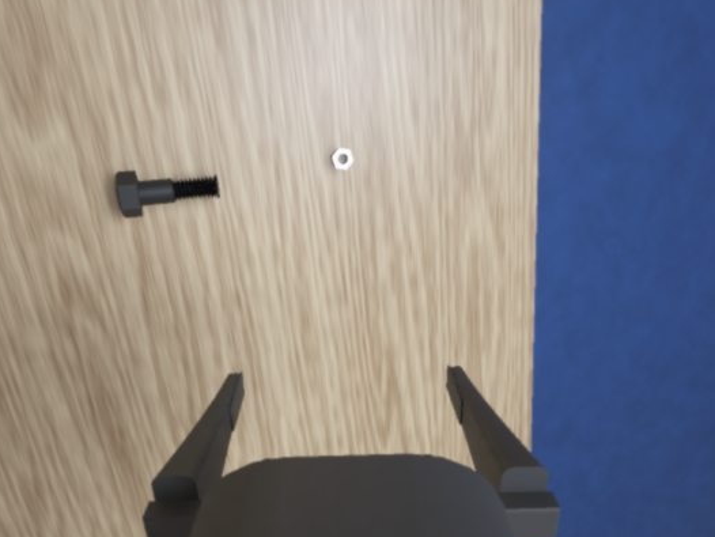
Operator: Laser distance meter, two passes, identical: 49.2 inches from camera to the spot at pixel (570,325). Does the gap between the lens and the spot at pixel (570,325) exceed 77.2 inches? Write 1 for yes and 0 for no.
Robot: 0
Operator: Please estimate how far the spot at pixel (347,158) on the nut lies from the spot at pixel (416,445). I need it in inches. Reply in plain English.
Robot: Straight line: 7.6 inches.
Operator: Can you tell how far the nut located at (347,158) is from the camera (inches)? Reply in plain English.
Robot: 10.9 inches from the camera.
